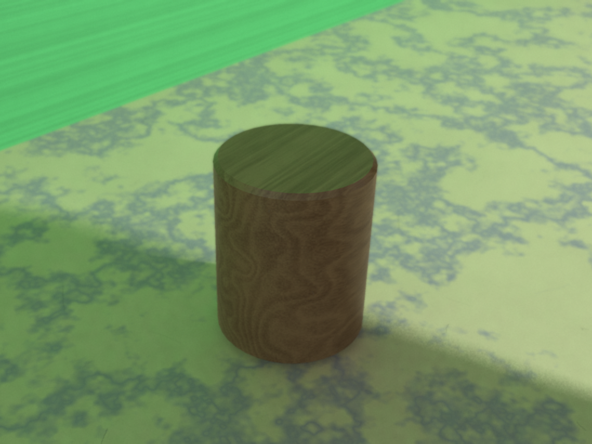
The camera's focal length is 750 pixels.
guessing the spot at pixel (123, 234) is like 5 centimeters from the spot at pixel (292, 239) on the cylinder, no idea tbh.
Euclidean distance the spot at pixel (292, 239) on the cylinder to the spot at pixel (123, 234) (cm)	10.7
